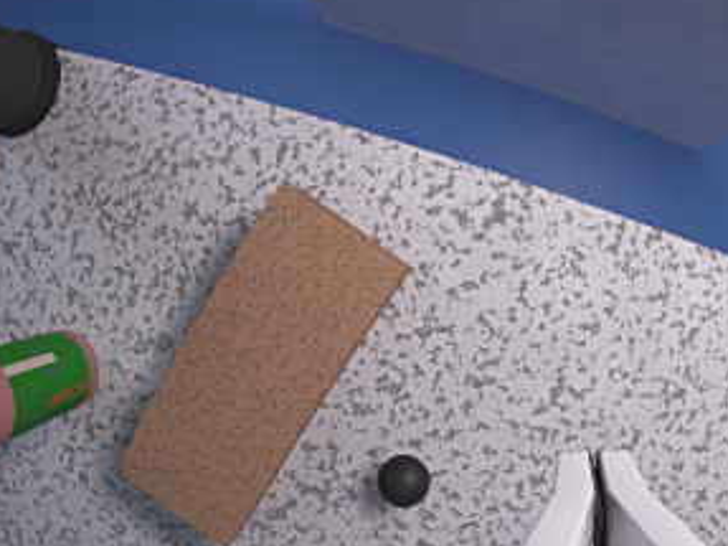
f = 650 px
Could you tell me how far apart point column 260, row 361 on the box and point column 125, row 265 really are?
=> 0.164 metres.
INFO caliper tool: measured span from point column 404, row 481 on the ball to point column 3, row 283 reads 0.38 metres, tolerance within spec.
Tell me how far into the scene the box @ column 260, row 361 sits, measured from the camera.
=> 0.41 metres.
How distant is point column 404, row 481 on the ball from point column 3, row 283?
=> 0.38 metres.
